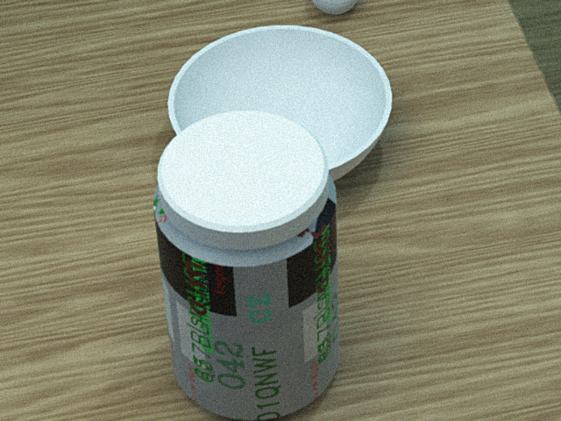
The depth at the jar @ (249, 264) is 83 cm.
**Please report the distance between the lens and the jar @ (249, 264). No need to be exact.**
83 cm.

